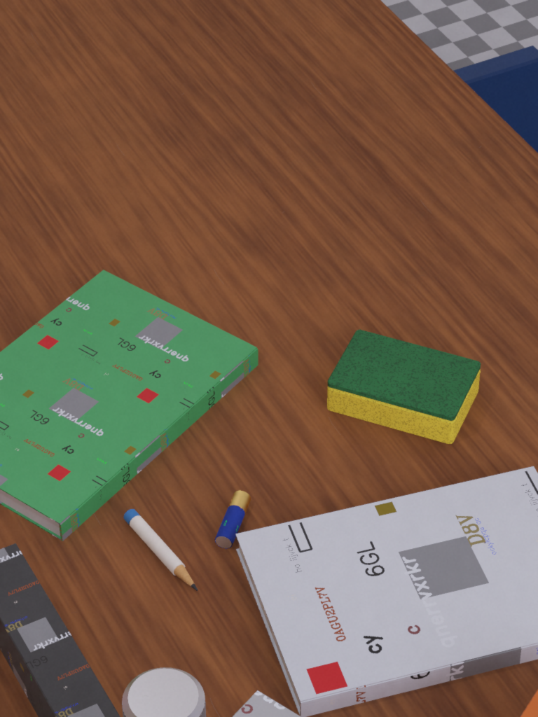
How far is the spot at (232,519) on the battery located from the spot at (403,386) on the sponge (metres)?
I'd say 0.19 m.
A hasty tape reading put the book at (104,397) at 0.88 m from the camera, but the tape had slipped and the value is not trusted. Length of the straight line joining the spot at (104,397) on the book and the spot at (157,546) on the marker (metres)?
It's about 0.16 m.
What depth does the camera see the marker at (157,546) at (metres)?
I'd say 1.54 m.
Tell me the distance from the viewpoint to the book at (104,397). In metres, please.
Somewhere near 1.65 m.
